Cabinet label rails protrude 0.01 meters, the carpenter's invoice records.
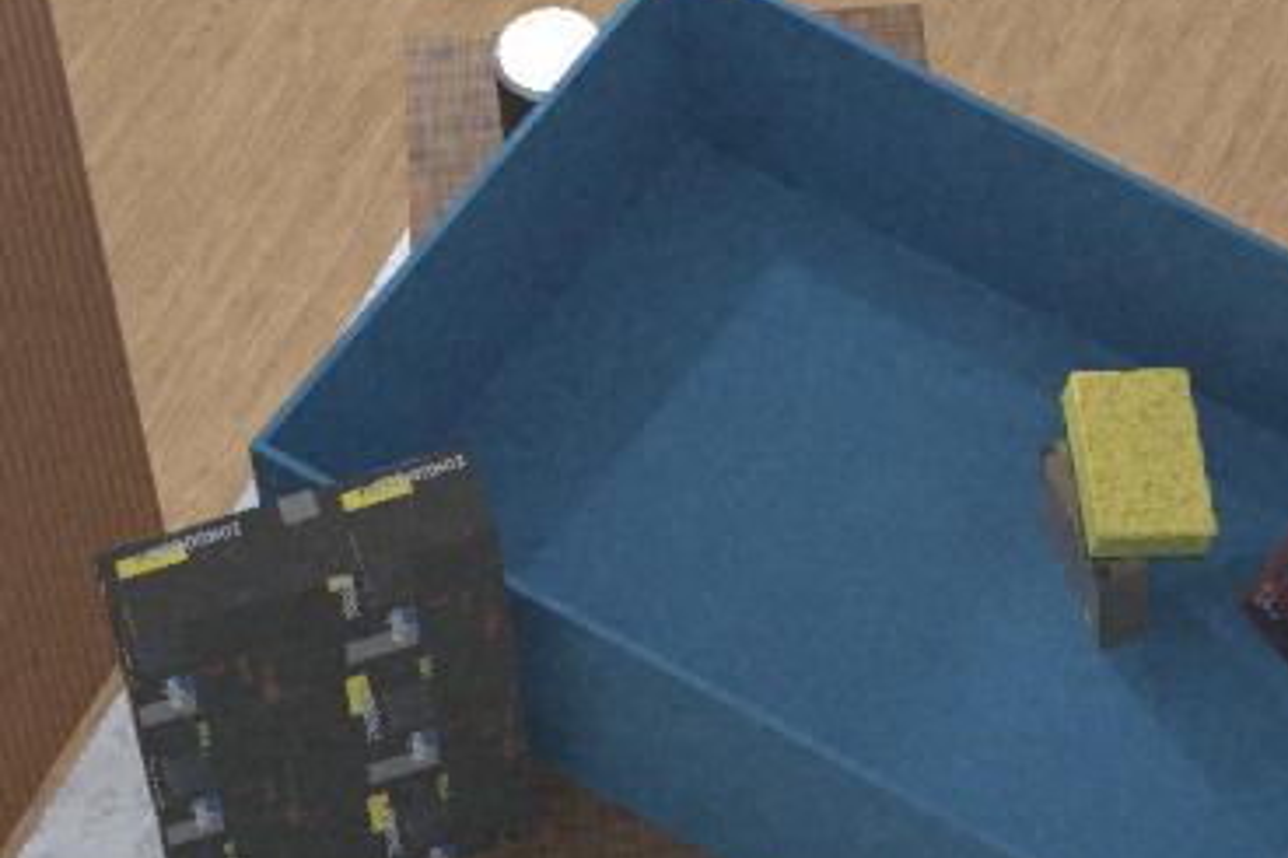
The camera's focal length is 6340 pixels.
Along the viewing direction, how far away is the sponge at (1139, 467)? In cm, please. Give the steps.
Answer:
Actual size ≈ 7.3 cm
Edge pixels: (1072, 477), (1203, 454)
Size in the image = √((1203 - 1072)² + (477 - 454)²) = 133 px
Distance = focal length × actual size / size in the image = 6340 × 7.3 / 133 = 348.0 cm
